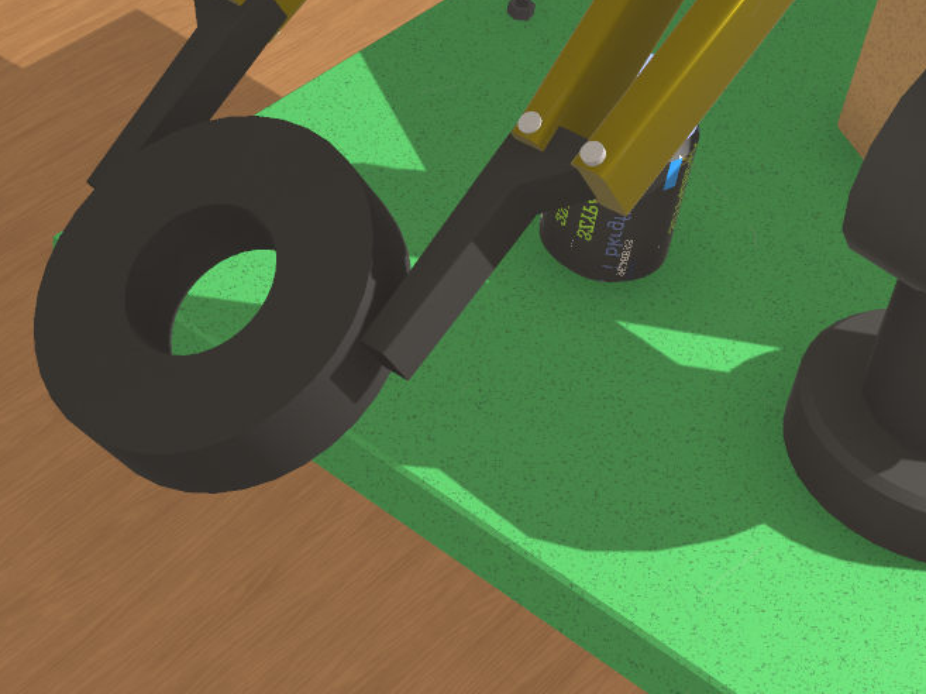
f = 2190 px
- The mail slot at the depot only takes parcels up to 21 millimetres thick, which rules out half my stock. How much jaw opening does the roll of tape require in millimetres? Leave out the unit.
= 69
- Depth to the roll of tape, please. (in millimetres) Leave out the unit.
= 426
